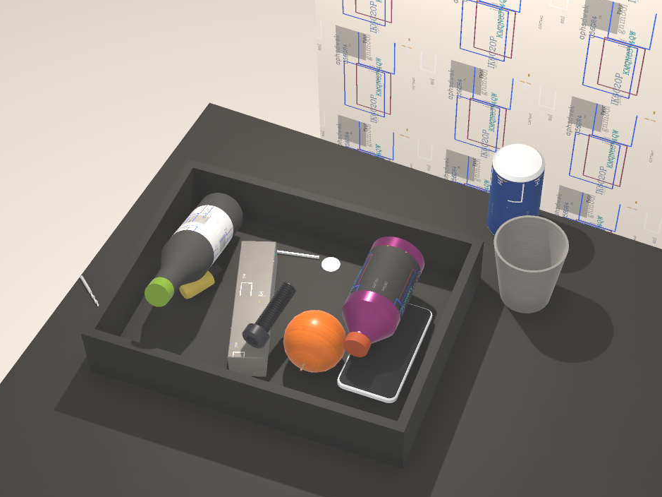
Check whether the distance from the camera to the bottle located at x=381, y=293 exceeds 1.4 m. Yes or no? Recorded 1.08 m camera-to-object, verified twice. no
